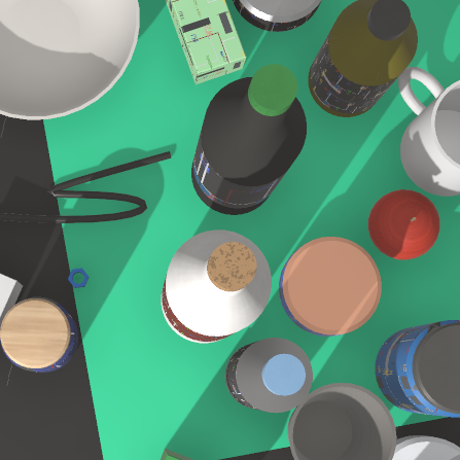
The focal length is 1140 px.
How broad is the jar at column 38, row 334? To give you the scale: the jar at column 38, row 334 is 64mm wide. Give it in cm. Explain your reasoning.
Real size ≈ 6.4 cm, as given
So the width is 6.4 cm.
